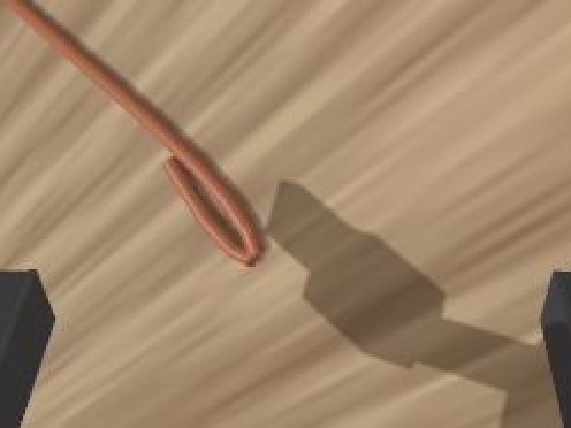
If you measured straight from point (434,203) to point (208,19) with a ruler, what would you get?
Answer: As the crow flies, point (434,203) to point (208,19) is 6.5cm.
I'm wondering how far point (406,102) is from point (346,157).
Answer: Taking depth into account, point (346,157) and point (406,102) are 1.9cm apart.
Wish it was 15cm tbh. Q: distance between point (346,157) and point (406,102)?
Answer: The distance from point (346,157) to point (406,102) is 1.9cm.
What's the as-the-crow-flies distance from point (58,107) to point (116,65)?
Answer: From point (58,107) to point (116,65) it is 2.6cm.
